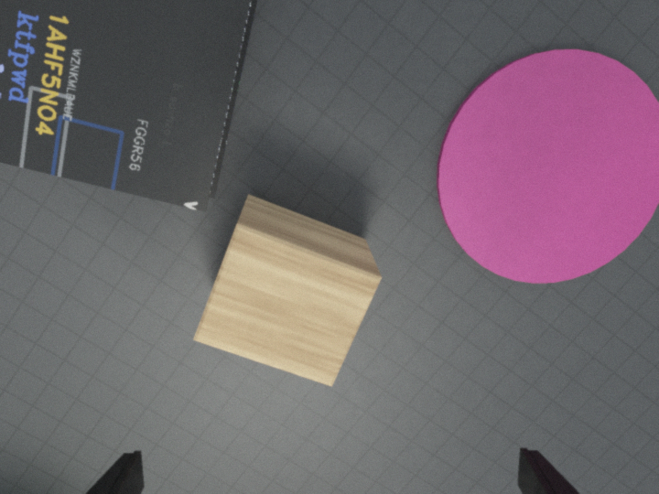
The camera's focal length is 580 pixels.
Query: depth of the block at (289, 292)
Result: 190 millimeters
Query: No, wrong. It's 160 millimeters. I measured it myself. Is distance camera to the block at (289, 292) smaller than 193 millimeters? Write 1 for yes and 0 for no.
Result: 1
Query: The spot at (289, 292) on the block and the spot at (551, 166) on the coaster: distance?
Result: 99 millimeters
